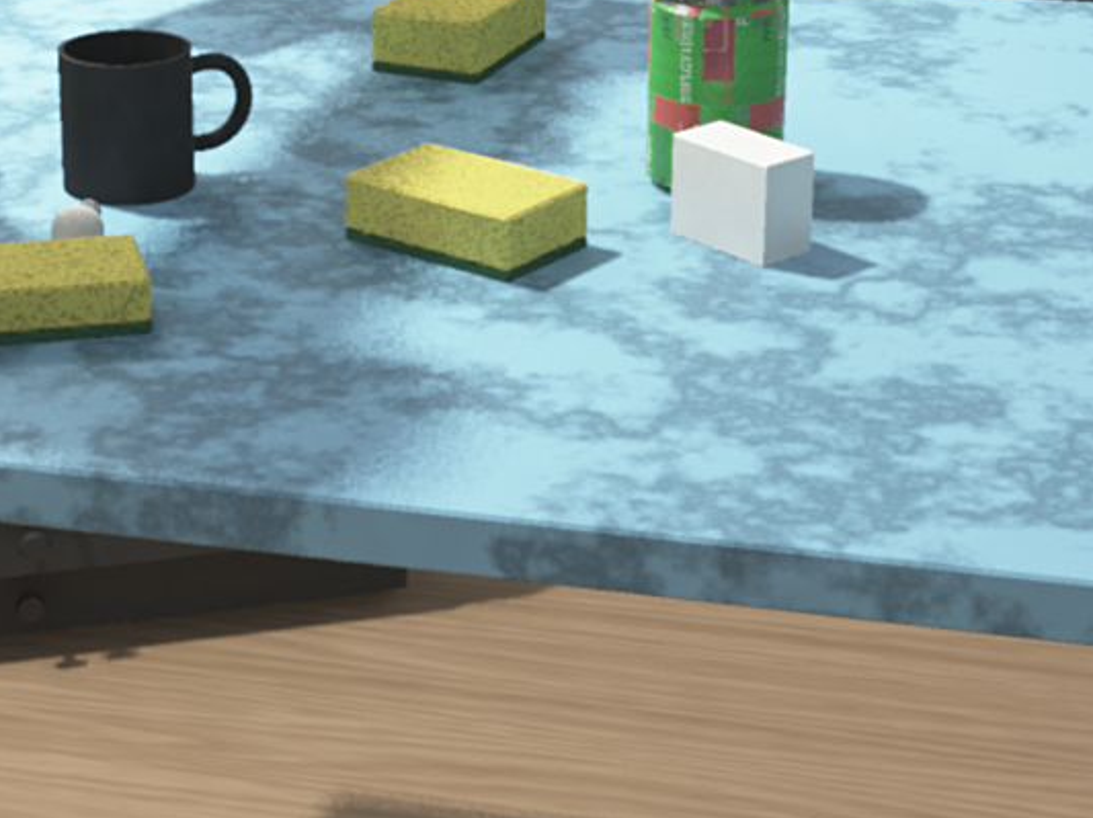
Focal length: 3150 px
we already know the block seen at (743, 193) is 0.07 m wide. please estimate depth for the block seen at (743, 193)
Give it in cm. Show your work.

True size: about 7.0 cm (as stated)
Endpoints: (673, 191), (811, 195)
Size in pixels = sqrt((811 - 673)^2 + (195 - 191)^2) = 138 px
Depth = focal length * true size / size in pixels = 3150 * 7.0 / 138 = 159.8 cm
